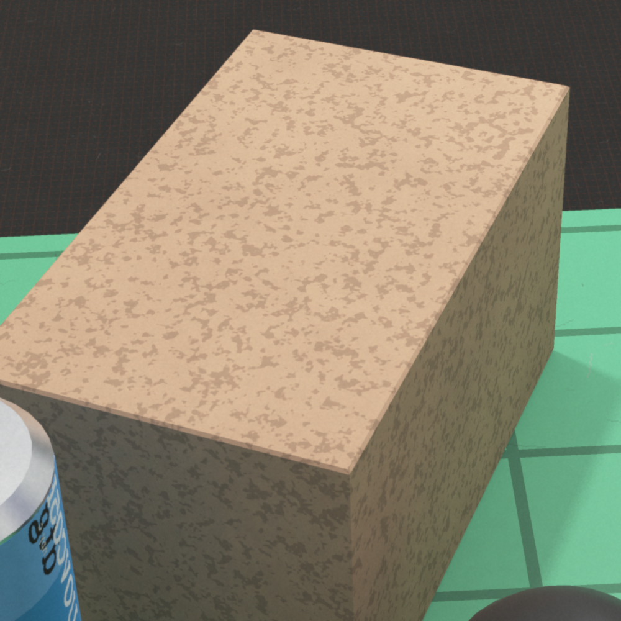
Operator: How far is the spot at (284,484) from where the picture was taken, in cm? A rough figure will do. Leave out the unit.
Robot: 42
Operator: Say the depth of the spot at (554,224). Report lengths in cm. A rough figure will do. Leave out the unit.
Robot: 56
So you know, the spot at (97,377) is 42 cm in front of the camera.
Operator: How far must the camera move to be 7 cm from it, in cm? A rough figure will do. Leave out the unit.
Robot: 35
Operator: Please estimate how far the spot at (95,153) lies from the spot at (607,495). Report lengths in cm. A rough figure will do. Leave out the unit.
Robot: 137
